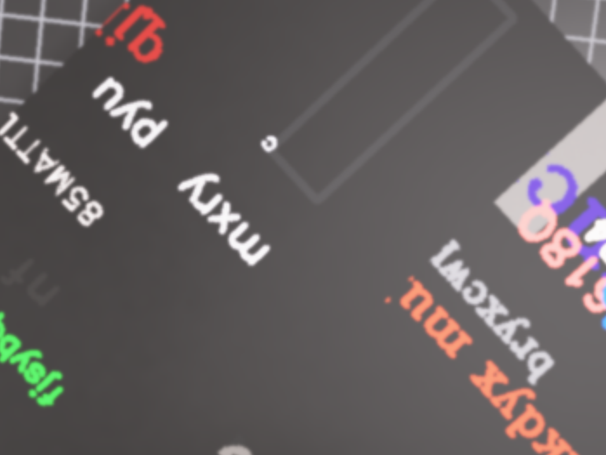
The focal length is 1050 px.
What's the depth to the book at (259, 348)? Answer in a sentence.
I'd estimate 226 mm.
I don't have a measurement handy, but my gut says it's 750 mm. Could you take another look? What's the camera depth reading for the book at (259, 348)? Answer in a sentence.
The camera is 226 mm from the book at (259, 348).
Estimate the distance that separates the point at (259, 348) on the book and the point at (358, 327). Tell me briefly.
Around 22 mm, point to point.
